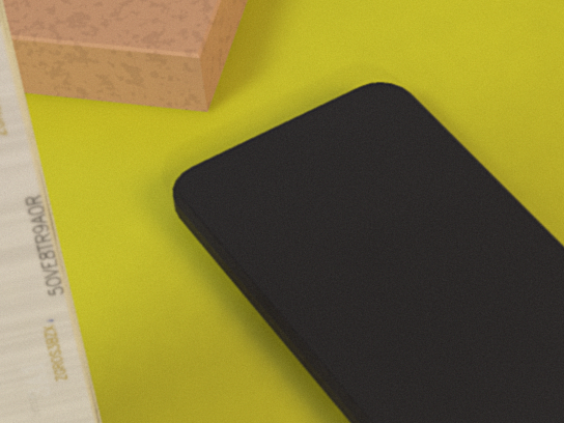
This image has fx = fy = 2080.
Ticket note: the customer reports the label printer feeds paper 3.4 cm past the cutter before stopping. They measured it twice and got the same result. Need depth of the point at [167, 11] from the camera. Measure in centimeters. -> Around 58.3 cm.
